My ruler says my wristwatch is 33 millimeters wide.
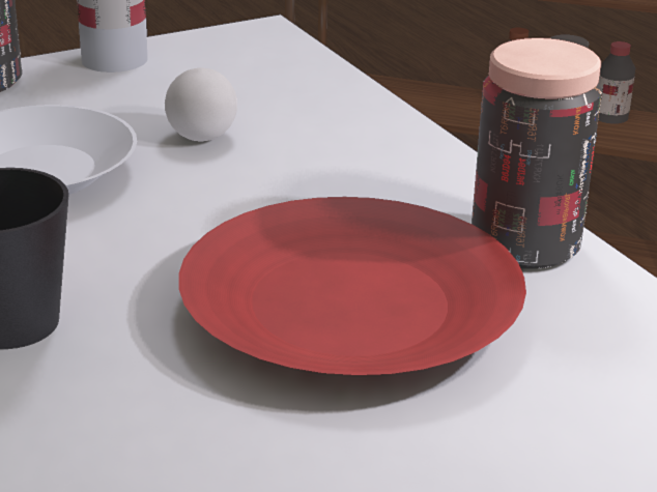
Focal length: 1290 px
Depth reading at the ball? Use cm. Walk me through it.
Actual span ≈ 5.5 cm
Edge pixels: (165, 104), (236, 104)
Span in pixels = 236 − 165 = 71 px
Depth = focal length × actual span ÷ span in pixels = 1290 × 5.5 ÷ 71 = 99.9 cm
